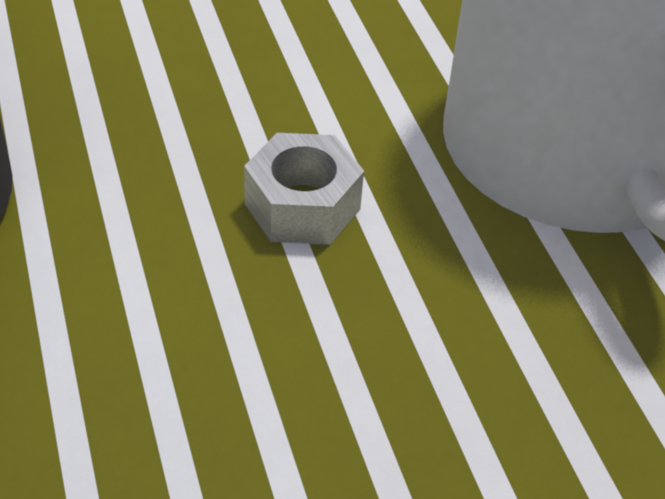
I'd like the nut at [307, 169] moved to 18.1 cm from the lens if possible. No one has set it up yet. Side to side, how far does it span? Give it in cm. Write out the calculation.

Distance from the camera ≈ 35.0 cm
Edge pixels: (244, 185), (362, 191)
Span in pixels = √((362 − 244)² + (191 − 185)²) = 118 px
Focal length ≈ 1130 px
True span = distance from the camera × span in pixels / focal length = 35.0 × 118 / 1130 = 3.7 cm
